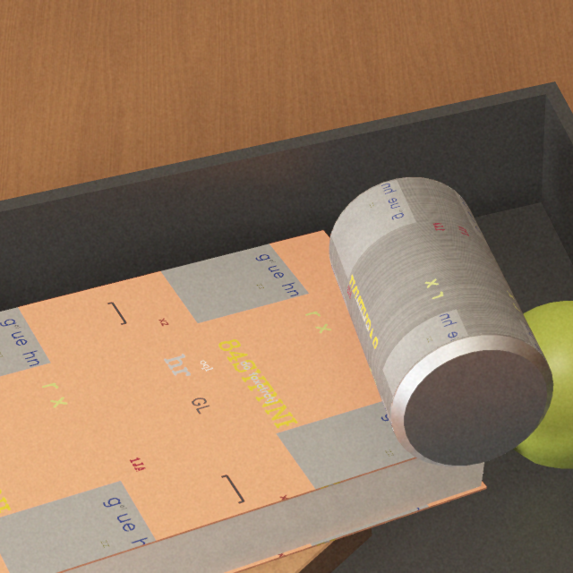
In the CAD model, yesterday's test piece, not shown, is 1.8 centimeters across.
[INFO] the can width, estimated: 6.4 centimeters
